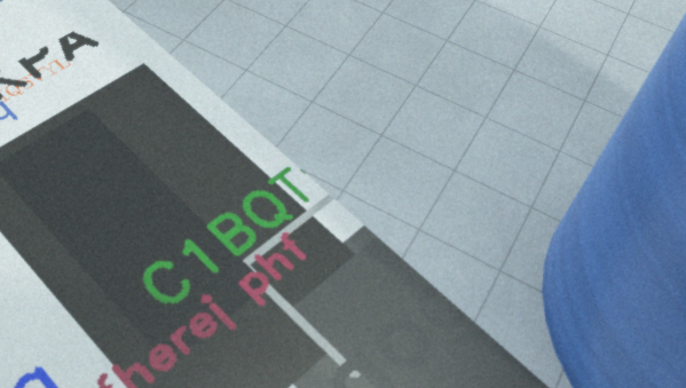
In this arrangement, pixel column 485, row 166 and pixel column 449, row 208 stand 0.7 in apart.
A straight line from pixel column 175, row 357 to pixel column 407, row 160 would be 3.1 in long.
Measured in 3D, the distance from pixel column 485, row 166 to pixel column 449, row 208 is 0.7 in.
